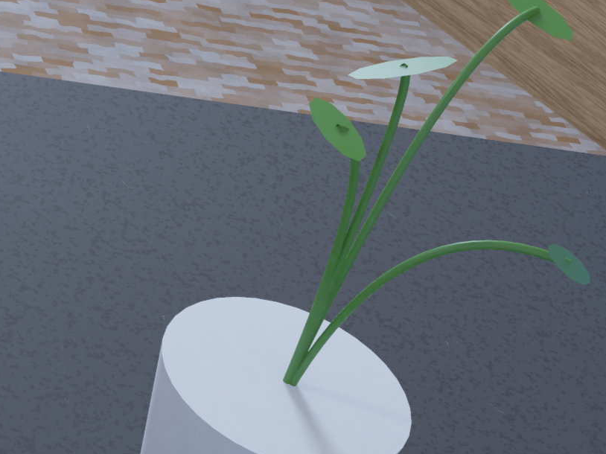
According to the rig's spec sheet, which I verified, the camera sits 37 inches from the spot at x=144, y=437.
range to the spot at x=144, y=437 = 37 inches
